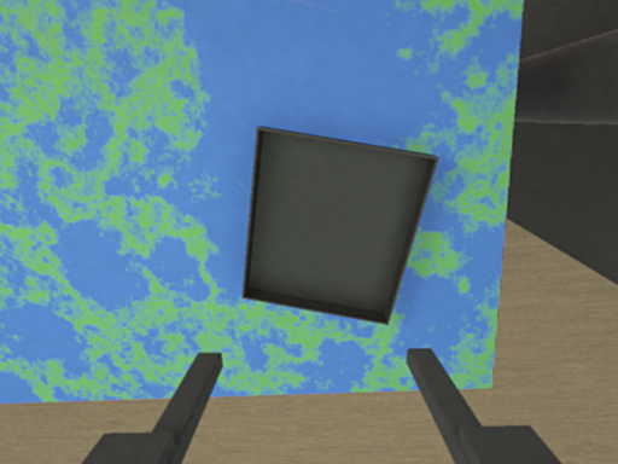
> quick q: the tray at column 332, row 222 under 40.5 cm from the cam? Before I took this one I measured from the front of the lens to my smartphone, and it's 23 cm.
yep
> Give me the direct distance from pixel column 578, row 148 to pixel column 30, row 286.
99.1 cm
